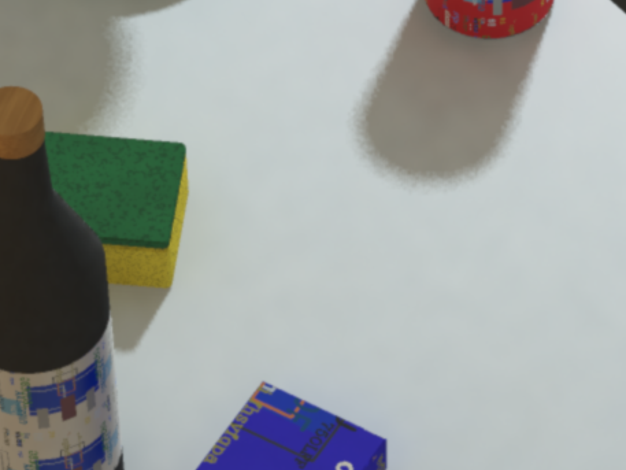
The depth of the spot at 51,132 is 2.48 m.
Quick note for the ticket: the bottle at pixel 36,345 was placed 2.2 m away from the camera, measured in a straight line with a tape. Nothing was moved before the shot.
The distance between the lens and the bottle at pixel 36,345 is 2.2 m.
